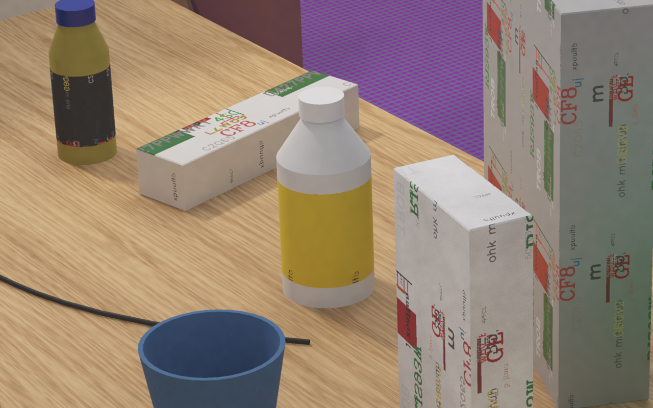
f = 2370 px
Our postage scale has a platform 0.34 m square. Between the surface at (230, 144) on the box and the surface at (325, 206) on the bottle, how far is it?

0.21 m

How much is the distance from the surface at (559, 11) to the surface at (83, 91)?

0.54 m

